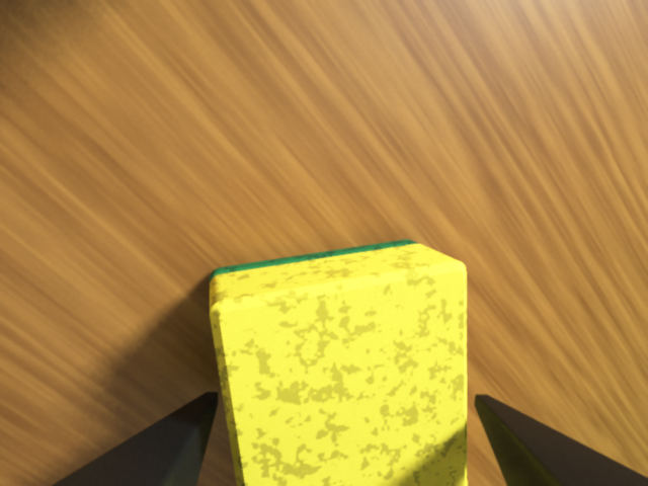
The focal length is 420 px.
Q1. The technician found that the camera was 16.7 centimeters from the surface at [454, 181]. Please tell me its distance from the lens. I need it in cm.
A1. 16.7 centimeters.

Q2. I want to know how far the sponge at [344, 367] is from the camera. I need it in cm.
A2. 12.7 centimeters.

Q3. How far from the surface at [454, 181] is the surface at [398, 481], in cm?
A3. 11.1 centimeters.

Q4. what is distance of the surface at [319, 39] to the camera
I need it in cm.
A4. 14.3 centimeters.

